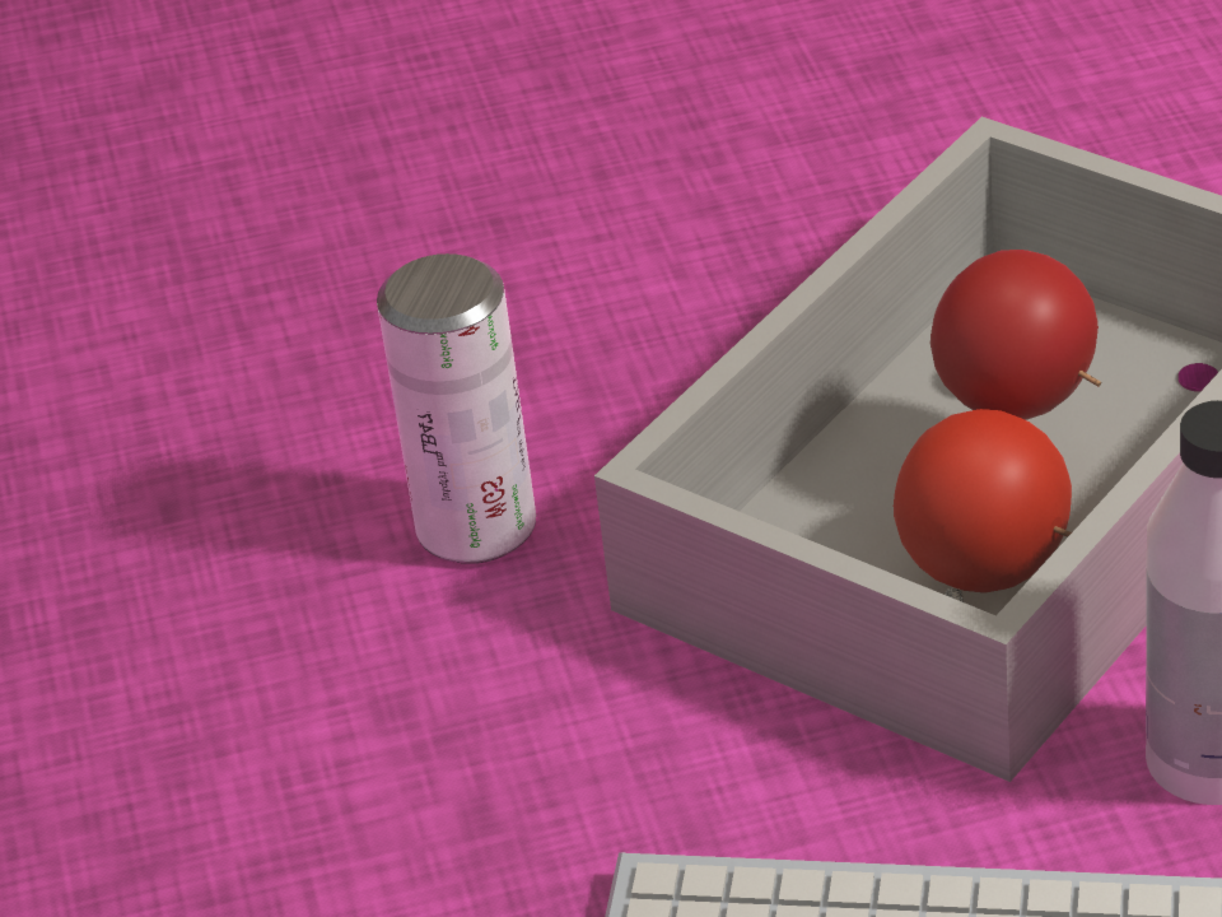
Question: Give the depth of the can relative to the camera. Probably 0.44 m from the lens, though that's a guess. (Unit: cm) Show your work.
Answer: Physical size ≈ 14.0 cm
Endpoints: (433, 254), (484, 562)
Size in the image = √((484 - 433)² + (562 - 254)²) = 312 px
Focal length ≈ 3560 px
Distance from the camera = focal length · physical size / size in the image = 3560 · 14.0 / 312 = 159.7 cm
